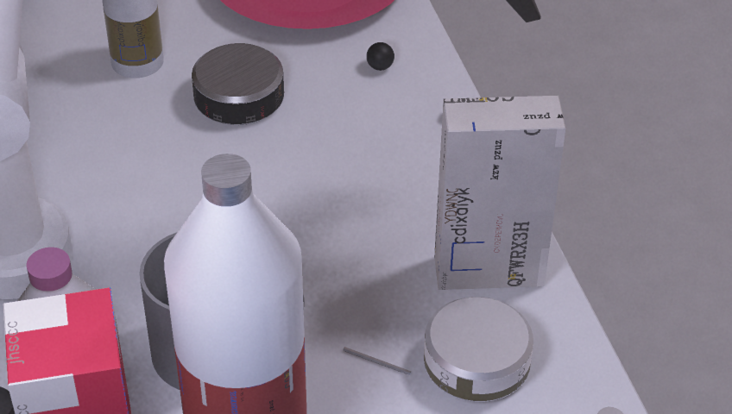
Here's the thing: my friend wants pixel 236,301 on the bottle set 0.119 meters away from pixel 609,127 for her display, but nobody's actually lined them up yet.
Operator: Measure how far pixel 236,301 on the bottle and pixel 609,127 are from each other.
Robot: 1.898 meters
